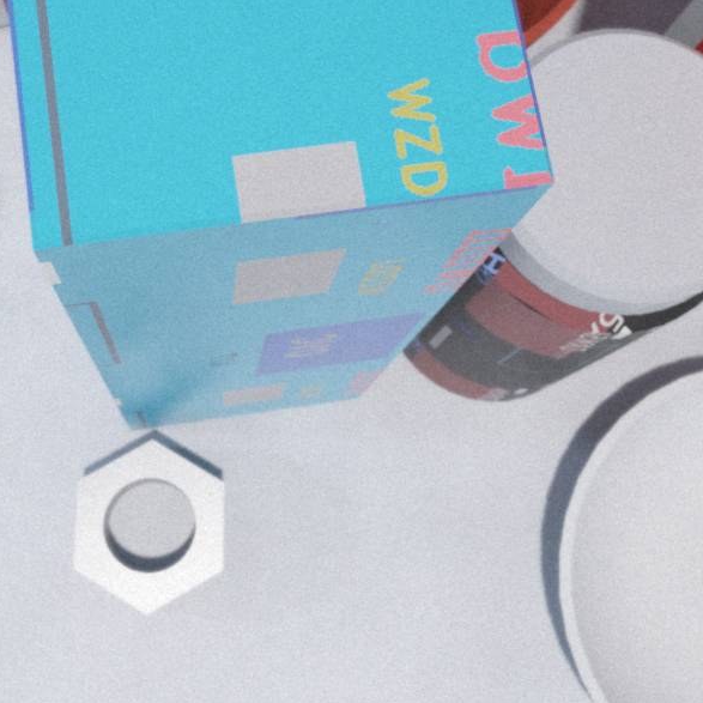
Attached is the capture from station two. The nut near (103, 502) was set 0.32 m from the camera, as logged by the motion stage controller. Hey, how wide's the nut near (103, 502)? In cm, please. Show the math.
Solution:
Distance = 32.0 cm (from the question)
Edge pixels: (76, 568), (223, 482)
Apparent size = √((223 − 76)² + (568 − 482)²) = 170 px
Focal length ≈ 1230 px
Actual size = distance × apparent size / focal length = 32.0 × 170 / 1230 = 4.4 cm
